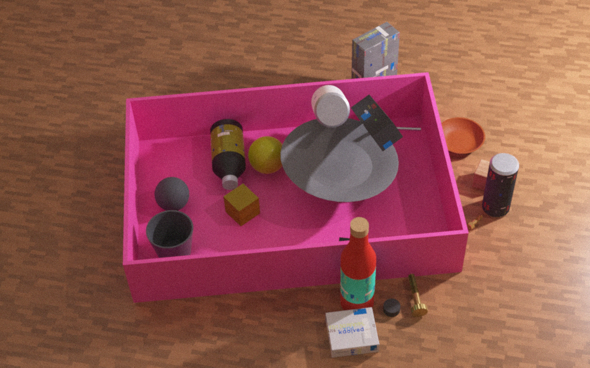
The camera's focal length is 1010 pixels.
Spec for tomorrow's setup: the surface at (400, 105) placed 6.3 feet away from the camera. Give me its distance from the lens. 6.8 feet
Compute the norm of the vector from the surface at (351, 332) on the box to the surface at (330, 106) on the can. 1.4 feet
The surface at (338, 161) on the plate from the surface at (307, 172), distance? 0.2 feet
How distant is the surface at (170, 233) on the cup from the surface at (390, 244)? 1.4 feet
